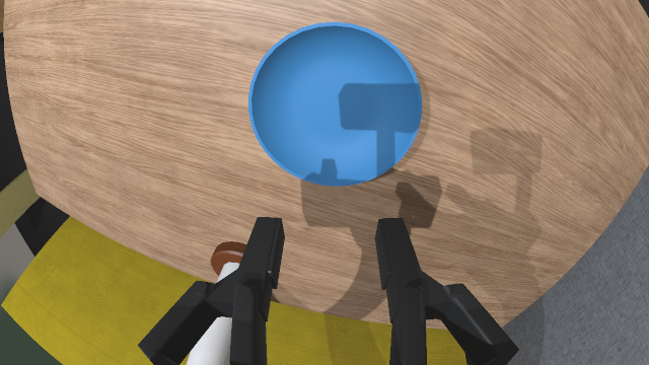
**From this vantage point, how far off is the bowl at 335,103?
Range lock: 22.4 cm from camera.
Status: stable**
22.4 cm

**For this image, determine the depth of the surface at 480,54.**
18.6 cm

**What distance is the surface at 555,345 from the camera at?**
30.2 cm

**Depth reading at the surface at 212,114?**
24.1 cm

